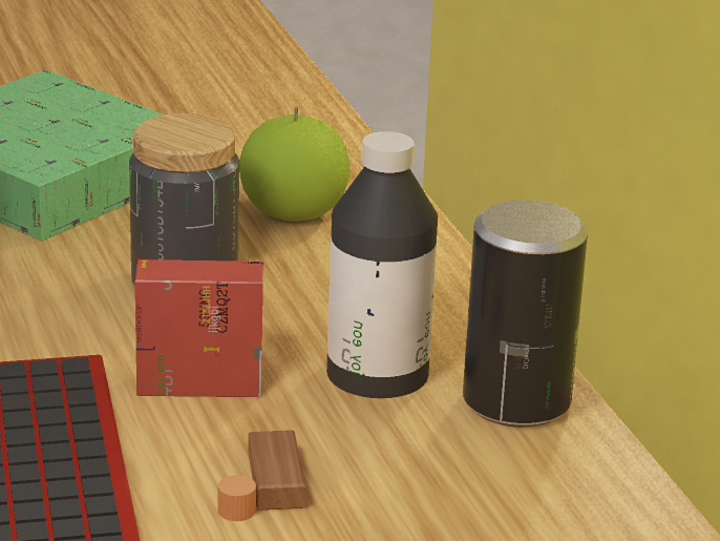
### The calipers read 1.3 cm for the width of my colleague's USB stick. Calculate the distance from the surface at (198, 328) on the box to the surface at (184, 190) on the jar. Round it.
Close to 12 cm.

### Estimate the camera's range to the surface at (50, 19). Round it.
About 180 cm from the camera.

